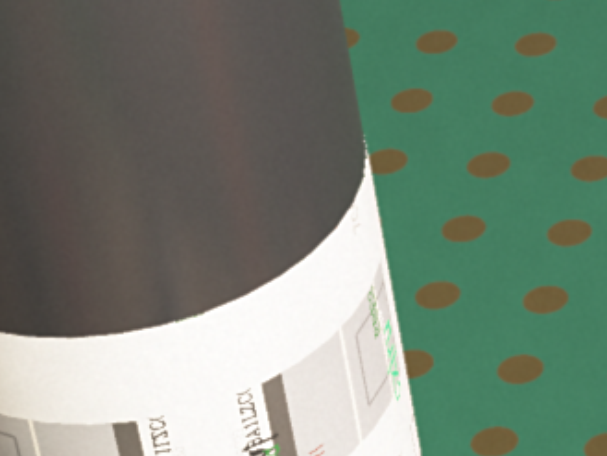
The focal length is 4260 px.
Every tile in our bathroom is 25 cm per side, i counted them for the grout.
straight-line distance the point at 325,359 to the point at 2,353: 6 cm
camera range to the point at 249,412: 74 cm
